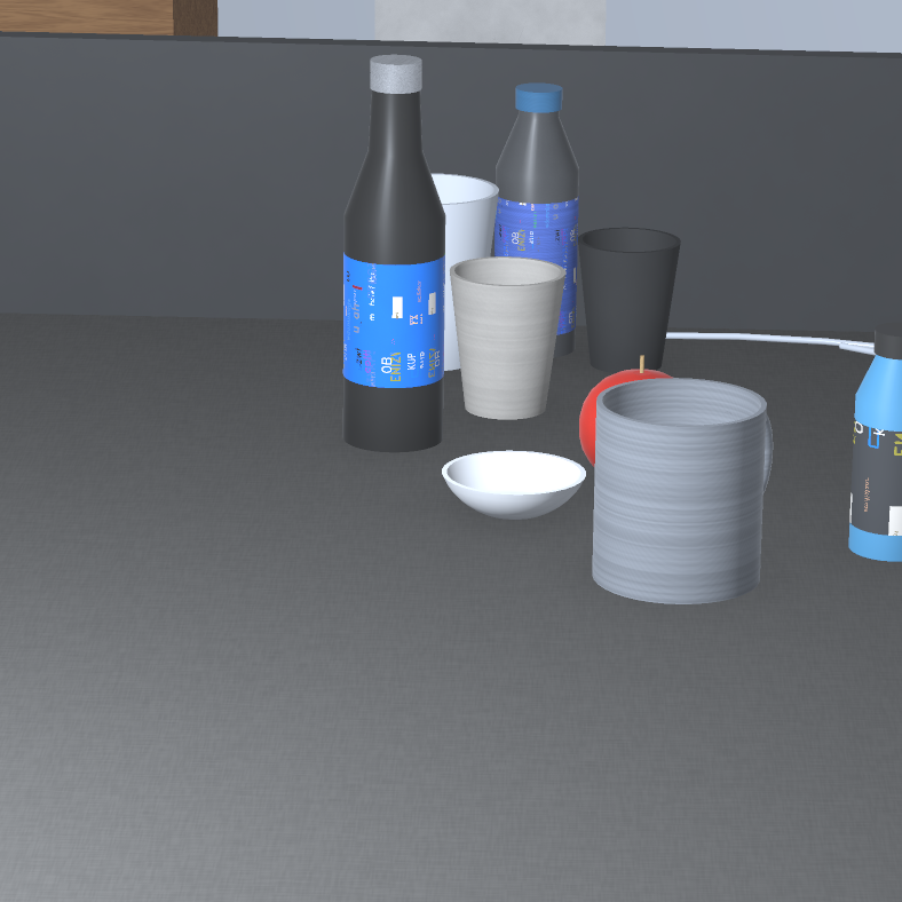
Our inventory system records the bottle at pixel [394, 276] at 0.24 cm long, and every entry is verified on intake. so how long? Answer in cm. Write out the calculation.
0.24 cm can't be right, so I'll go by the picture.
Distance from the camera ≈ 224.6 cm
Edges: (394, 55), (394, 451)
Size in the image = 451 − 55 = 396 px
Focal length ≈ 3830 px
Real size = distance from the camera × size in the image ÷ focal length = 224.6 × 396 ÷ 3830 = 23.2 cm
